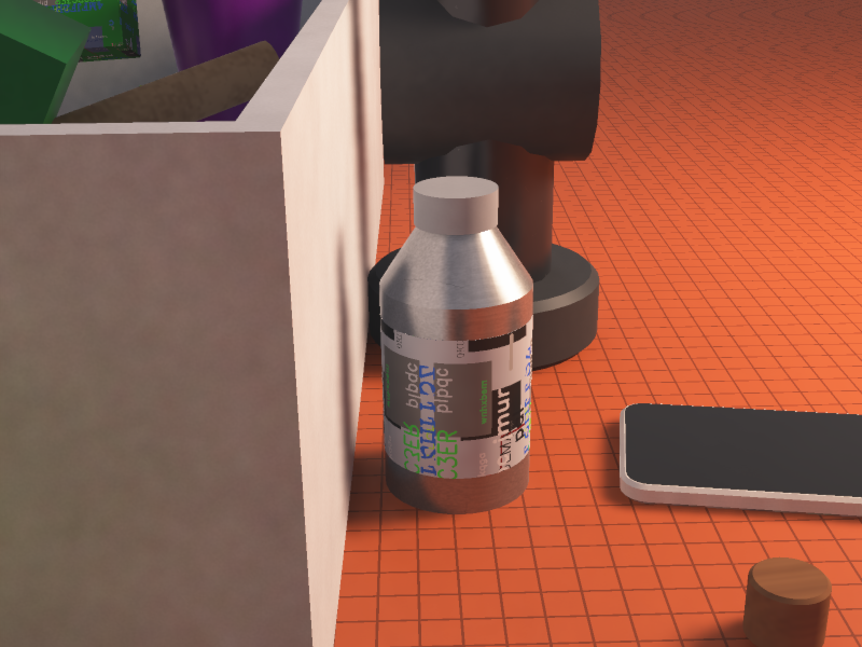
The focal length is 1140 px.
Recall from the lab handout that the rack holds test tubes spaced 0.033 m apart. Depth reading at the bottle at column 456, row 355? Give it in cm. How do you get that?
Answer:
Actual span ≈ 5.4 cm
Endpoints: (381, 345), (531, 345)
Apparent span = 531 - 381 = 150 px
Distance from the camera = focal length × actual span / apparent span = 1140 × 5.4 / 150 = 41.0 cm
